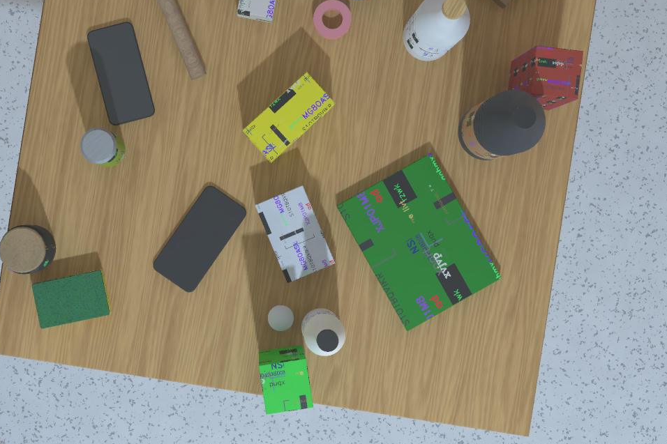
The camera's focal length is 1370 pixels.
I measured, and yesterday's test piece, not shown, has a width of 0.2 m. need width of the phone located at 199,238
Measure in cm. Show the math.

Distance from the camera ≈ 210.8 cm
Edge pixels: (179, 224), (219, 252)
Size in the image = sqrt((219 - 179)^2 + (252 - 224)^2) = 49 px
True size = distance from the camera * size in the image / focal length = 210.8 * 49 / 1370 = 7.5 cm
